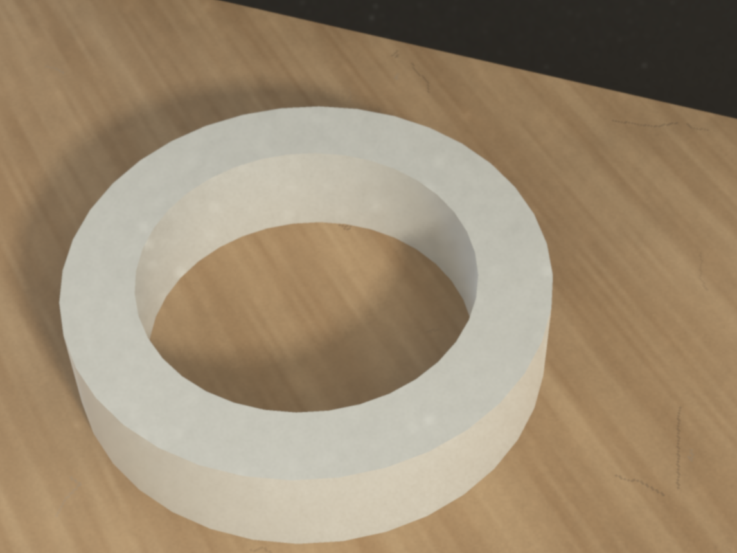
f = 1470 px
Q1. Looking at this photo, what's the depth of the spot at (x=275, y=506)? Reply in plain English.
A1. Close to 298 millimeters.

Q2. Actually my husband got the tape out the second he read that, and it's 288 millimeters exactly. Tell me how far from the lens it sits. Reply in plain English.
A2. According to the information above, 288 millimeters.

